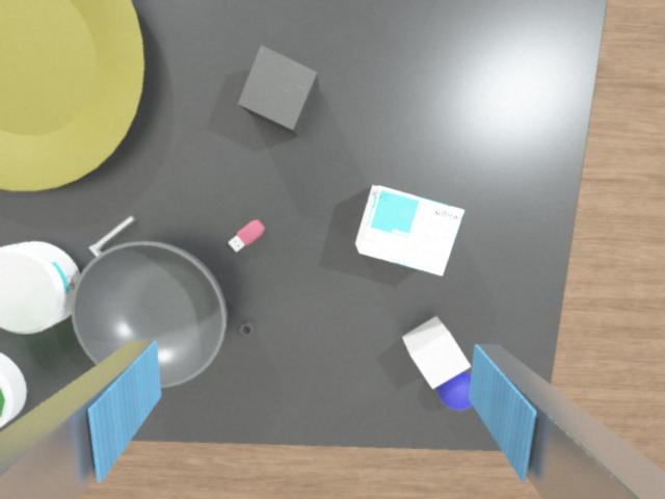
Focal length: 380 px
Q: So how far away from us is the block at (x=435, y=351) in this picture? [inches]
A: 13.9 inches
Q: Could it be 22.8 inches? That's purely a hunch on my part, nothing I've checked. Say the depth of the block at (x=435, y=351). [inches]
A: 13.9 inches
